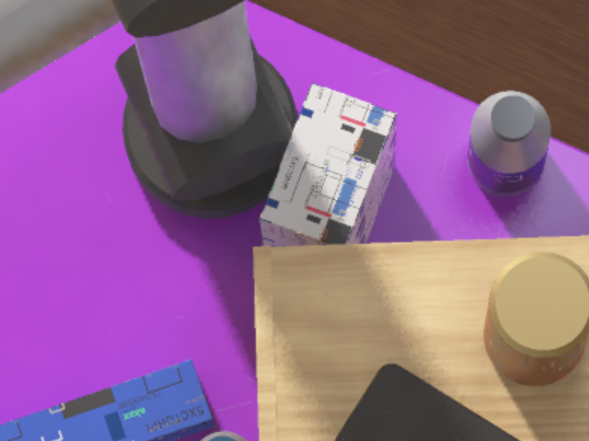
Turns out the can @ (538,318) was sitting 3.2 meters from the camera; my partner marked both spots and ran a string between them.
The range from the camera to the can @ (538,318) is 3.2 meters.
